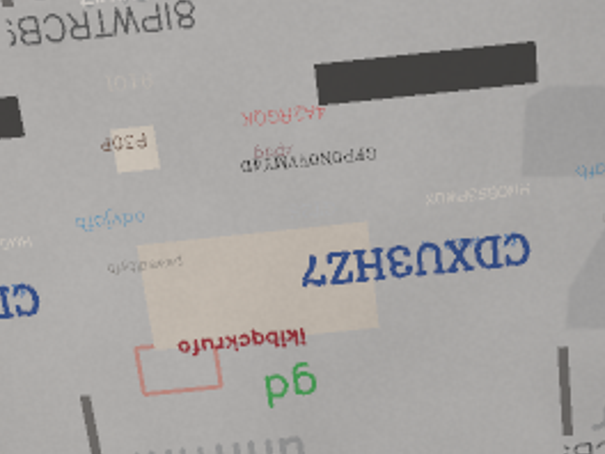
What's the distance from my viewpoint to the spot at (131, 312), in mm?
Estimated at 195 millimeters.

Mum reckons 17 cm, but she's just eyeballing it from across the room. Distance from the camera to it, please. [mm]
195 millimeters, roughly.

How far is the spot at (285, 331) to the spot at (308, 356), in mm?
Around 5 millimeters.

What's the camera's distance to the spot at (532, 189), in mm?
The camera is 187 millimeters from the spot at (532, 189).

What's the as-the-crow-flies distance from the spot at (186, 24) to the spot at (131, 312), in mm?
approx 43 millimeters

